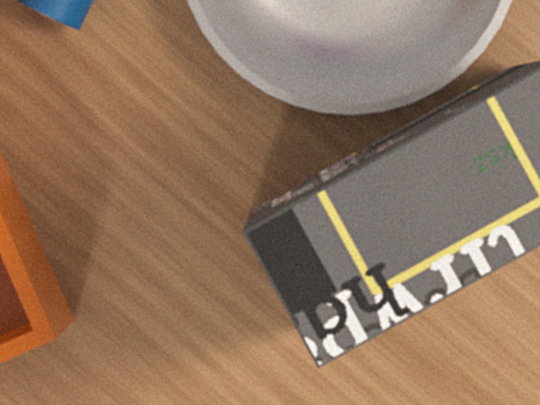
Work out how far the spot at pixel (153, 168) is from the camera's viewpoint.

91.2 cm

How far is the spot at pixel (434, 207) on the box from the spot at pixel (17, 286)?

14.5 cm

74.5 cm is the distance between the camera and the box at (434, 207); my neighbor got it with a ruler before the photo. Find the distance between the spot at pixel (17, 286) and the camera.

83.2 cm

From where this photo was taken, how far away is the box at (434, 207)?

74.5 cm

